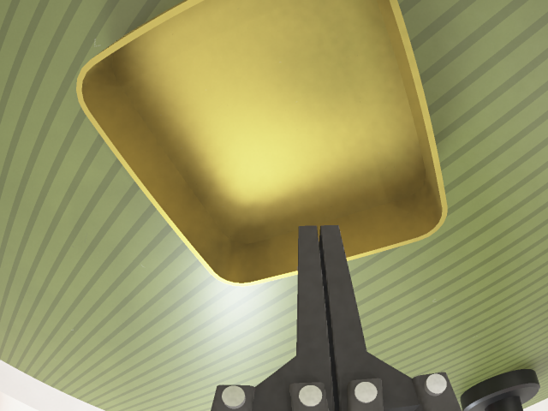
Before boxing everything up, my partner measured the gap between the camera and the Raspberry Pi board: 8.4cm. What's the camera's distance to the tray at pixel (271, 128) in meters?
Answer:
0.143 metres.
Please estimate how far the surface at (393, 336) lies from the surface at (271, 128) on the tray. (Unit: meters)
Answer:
0.18 metres.
